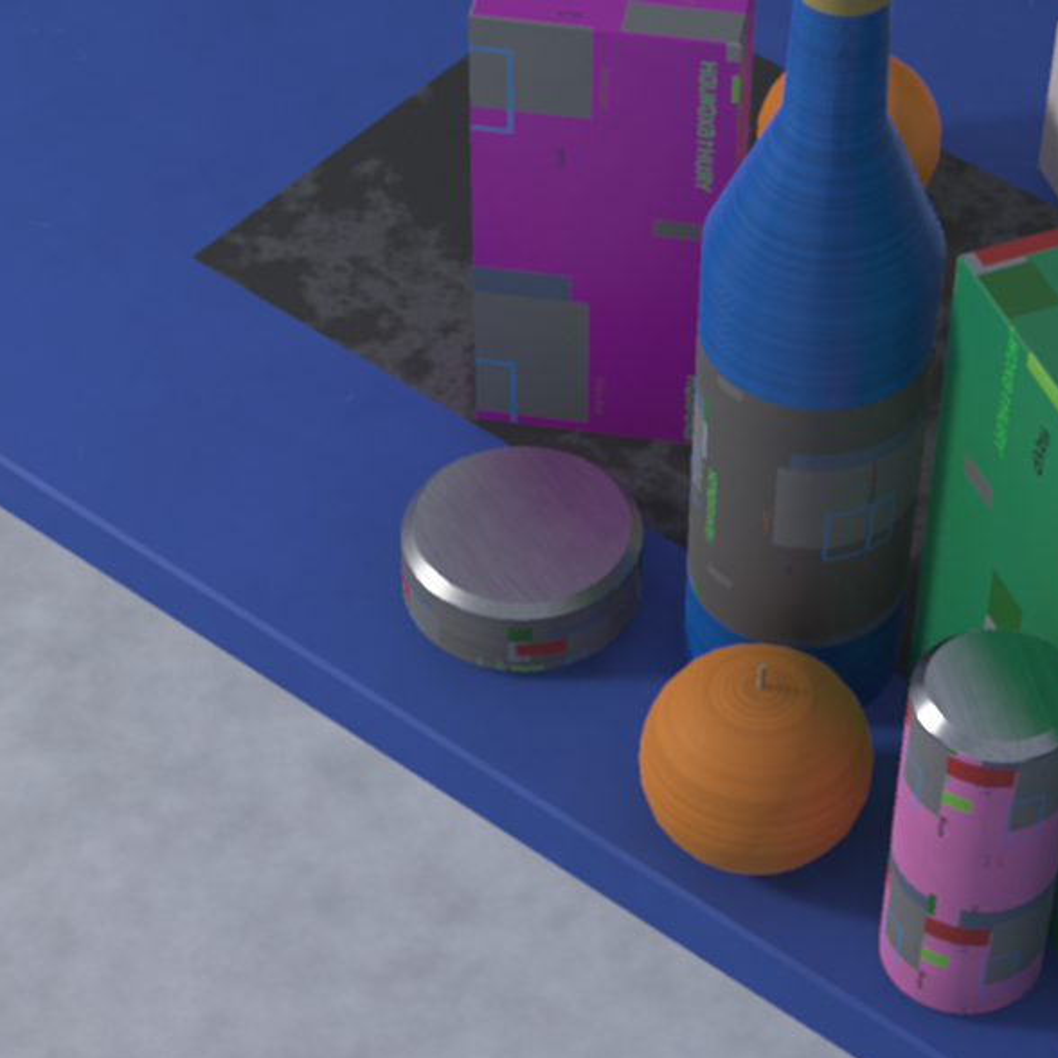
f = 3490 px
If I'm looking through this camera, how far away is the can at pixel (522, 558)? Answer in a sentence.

Seen from the camera, the can at pixel (522, 558) lies at a depth of 1.21m.

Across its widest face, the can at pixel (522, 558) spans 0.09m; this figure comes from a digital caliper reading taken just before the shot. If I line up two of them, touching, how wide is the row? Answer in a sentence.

That comes to 0.18m.

